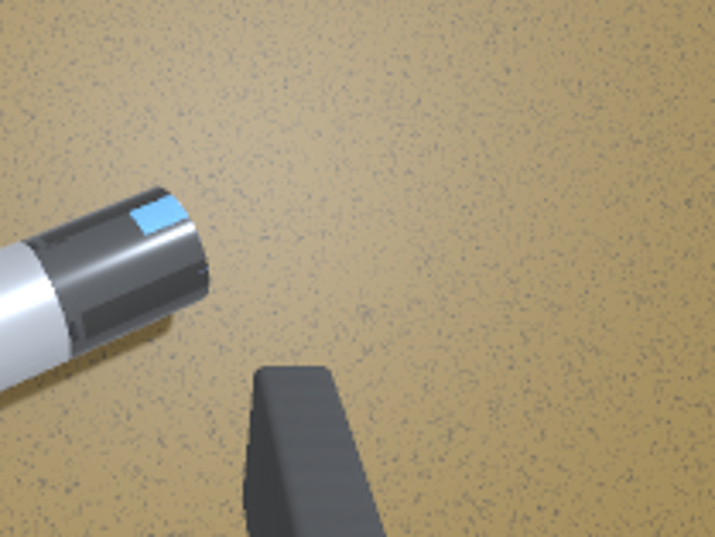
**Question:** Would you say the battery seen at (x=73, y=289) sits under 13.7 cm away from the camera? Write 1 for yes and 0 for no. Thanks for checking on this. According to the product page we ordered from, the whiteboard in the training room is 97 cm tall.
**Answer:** 0

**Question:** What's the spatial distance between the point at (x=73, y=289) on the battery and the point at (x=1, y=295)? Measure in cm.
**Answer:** 1.4 cm

